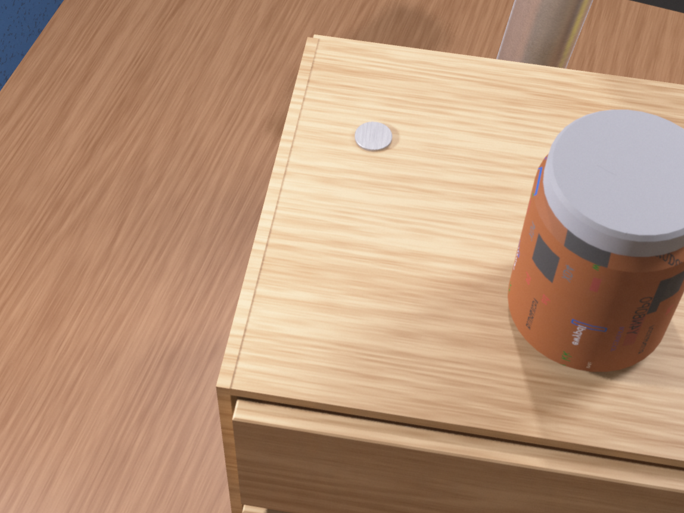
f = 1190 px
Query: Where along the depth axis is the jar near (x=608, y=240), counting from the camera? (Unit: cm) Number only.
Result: 51.2
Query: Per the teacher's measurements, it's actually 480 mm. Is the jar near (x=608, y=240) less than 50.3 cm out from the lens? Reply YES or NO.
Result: YES
